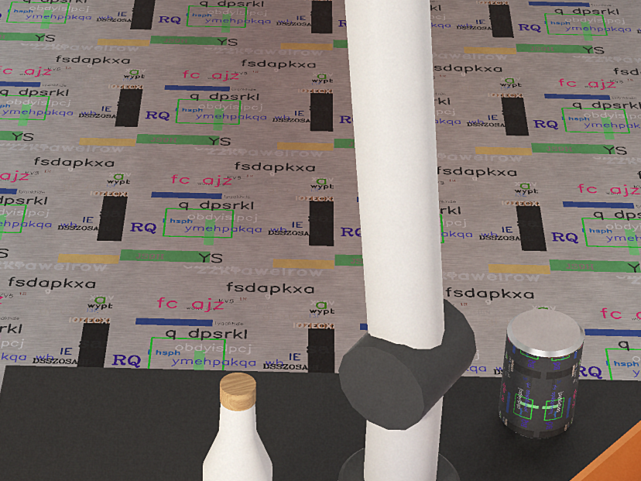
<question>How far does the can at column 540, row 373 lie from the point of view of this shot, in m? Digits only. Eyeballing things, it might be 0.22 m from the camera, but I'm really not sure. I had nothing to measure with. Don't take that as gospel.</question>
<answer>1.91</answer>
